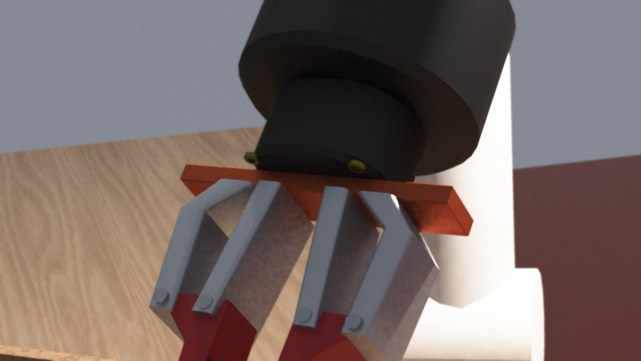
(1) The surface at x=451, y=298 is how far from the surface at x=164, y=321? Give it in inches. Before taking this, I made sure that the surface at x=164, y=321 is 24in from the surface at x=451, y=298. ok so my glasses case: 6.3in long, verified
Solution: 24
